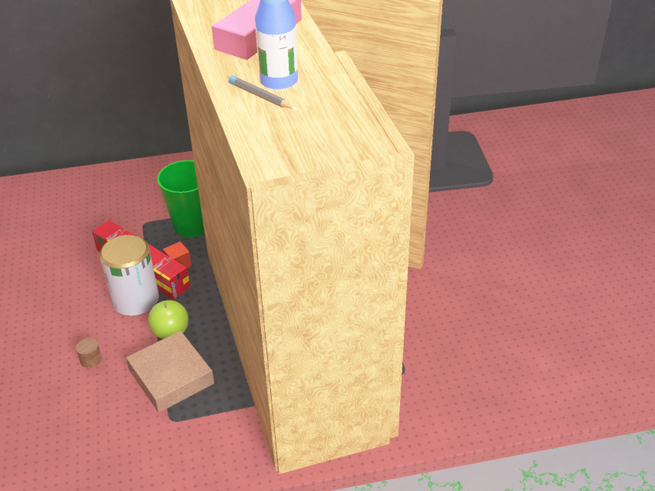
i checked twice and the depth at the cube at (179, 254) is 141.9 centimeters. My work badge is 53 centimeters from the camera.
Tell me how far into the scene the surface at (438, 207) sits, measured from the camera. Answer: 154.6 centimeters
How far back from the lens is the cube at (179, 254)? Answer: 141.9 centimeters
